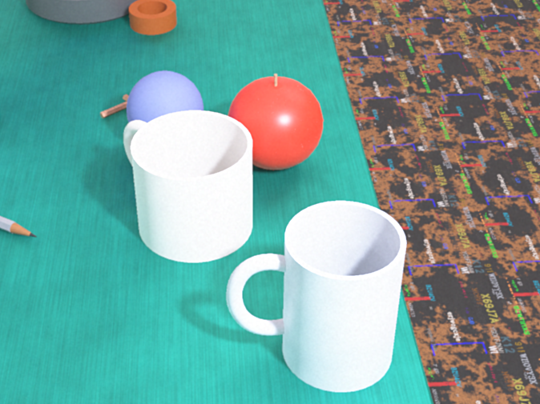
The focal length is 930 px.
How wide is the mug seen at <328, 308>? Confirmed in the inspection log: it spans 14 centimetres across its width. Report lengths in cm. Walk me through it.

Actual size = 14.0 cm (given)
Answer: 14.0 cm
